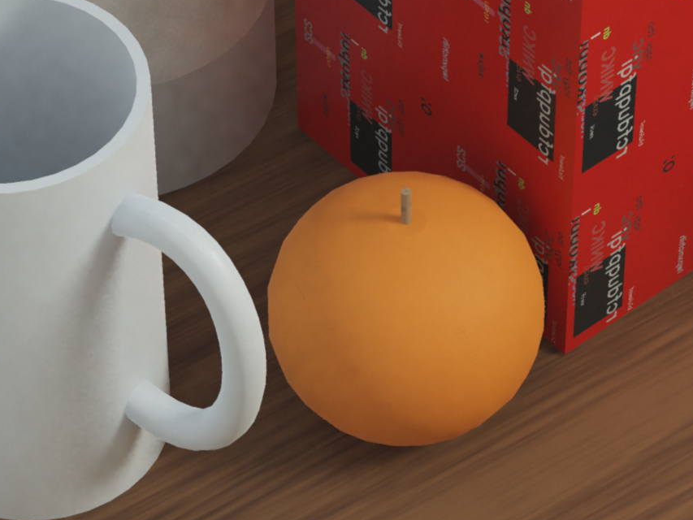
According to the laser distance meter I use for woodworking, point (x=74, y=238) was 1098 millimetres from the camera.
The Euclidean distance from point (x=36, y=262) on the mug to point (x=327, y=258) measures 99 millimetres.
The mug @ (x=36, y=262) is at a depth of 1099 millimetres.
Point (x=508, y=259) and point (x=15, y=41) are 157 millimetres apart.
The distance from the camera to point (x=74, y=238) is 1098 millimetres.
